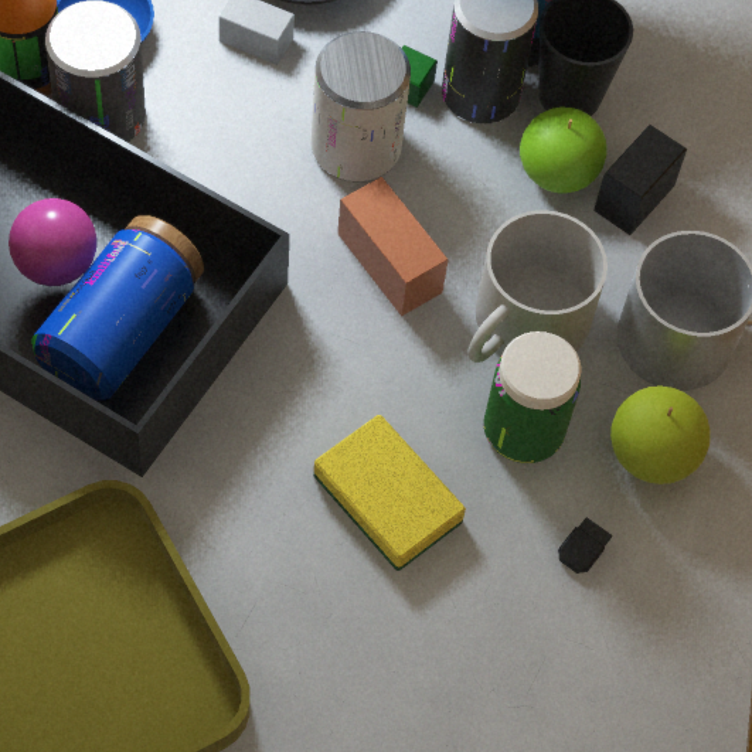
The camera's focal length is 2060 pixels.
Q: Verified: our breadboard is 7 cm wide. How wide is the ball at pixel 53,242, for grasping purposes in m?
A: 0.07
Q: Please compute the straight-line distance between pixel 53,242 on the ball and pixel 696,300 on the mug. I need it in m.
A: 0.5
